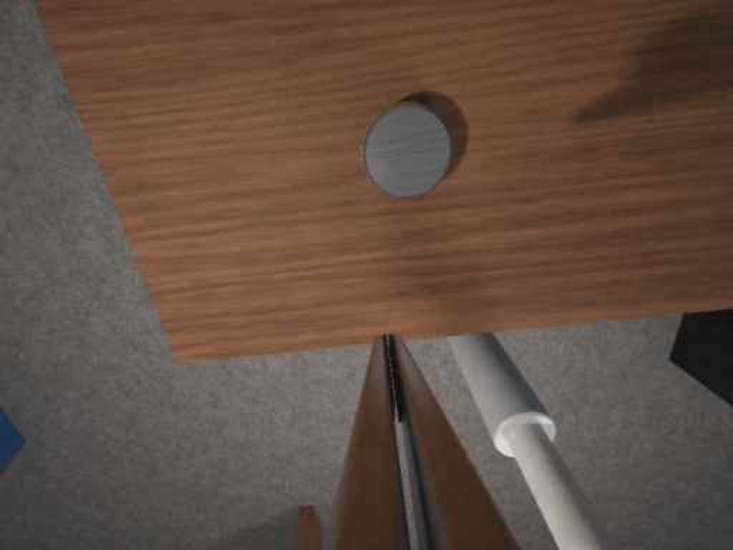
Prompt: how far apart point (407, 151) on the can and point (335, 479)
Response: A straight line from point (407, 151) on the can to point (335, 479) would be 60.2 in long.

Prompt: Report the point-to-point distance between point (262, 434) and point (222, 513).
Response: A straight line from point (262, 434) to point (222, 513) would be 21.2 in long.

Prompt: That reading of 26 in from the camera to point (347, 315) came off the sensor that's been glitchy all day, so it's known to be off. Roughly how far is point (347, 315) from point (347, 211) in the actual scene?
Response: The direct distance between point (347, 315) and point (347, 211) works out to 5.1 in.

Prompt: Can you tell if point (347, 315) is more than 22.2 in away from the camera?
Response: No.

